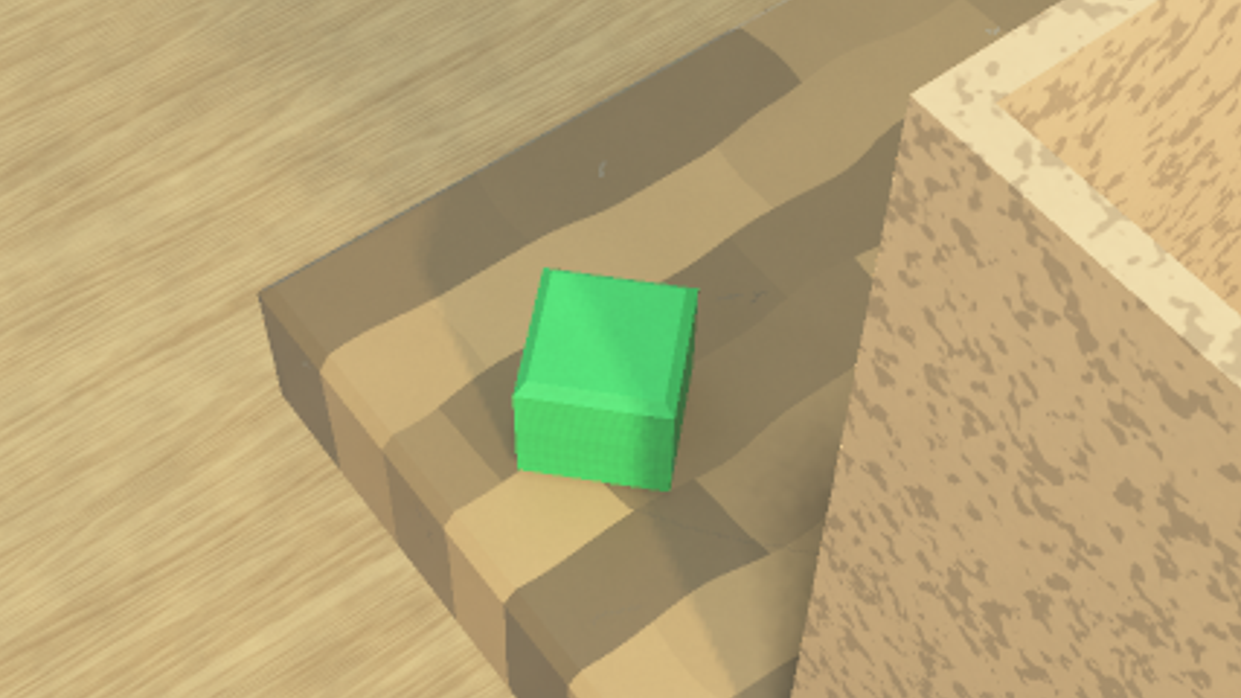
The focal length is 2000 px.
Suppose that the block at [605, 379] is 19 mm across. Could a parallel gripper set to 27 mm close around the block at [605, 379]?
Yes.
